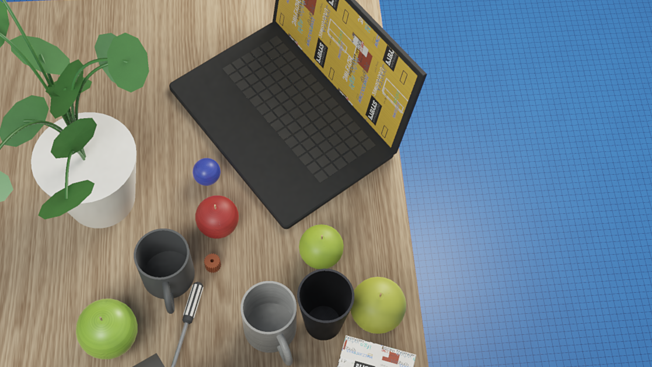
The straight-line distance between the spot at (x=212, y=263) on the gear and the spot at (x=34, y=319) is 0.9 feet.
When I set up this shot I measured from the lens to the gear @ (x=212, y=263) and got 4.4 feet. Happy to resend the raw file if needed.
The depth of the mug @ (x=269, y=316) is 4.3 feet.
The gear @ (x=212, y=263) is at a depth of 4.4 feet.
